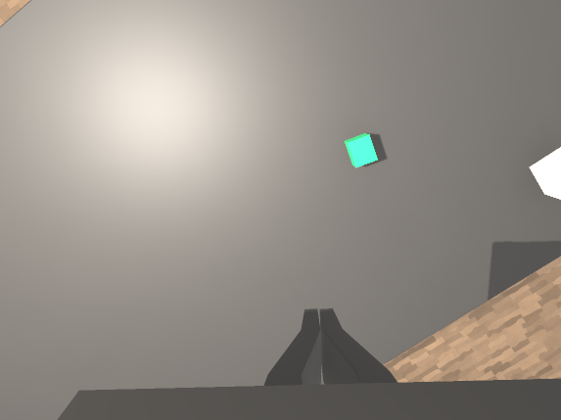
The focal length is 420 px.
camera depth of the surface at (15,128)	41.3cm
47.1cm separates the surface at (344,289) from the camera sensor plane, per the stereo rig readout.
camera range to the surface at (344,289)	47.1cm
